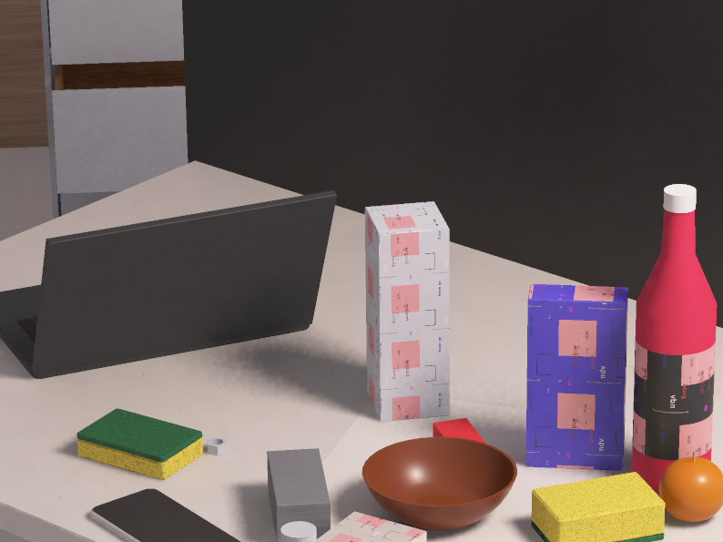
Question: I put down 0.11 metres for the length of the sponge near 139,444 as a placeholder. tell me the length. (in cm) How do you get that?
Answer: Depth ≈ 331.4 cm
Endpoints: (84, 428), (194, 459)
Span in pixels = √((194 − 84)² + (459 − 428)²) = 114 px
Focal length ≈ 3390 px
Physical span = depth × span in pixels ÷ focal length = 331.4 × 114 ÷ 3390 = 11.1 cm
